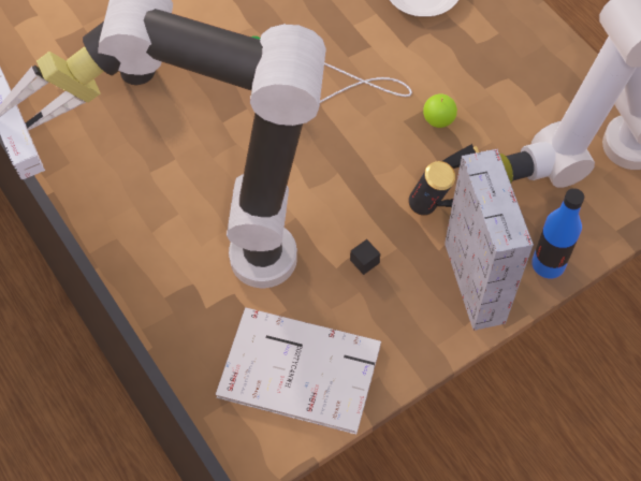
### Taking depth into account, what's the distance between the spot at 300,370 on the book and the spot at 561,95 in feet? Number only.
2.5

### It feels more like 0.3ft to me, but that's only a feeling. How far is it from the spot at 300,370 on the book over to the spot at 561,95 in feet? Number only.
2.5

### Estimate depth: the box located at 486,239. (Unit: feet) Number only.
5.3

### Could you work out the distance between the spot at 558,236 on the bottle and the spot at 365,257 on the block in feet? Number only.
1.1

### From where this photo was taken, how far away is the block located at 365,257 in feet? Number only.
6.1

